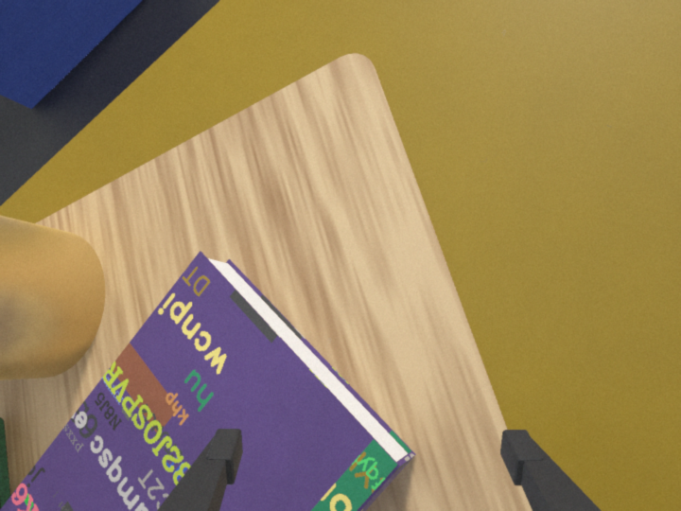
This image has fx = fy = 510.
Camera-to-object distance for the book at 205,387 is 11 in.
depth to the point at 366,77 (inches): 12
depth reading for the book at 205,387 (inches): 11
